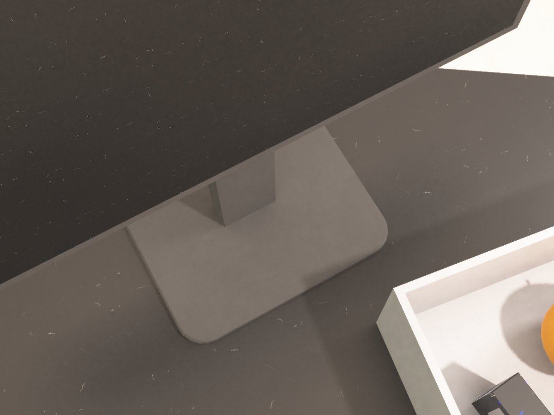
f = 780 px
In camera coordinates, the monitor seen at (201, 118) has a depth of 52 cm.
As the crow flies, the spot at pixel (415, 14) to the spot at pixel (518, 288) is 31 cm.
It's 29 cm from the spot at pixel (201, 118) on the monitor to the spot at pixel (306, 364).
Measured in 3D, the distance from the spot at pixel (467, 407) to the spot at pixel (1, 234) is 42 cm.
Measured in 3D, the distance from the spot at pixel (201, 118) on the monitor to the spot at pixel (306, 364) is 29 cm.
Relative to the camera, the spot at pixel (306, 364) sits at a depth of 71 cm.
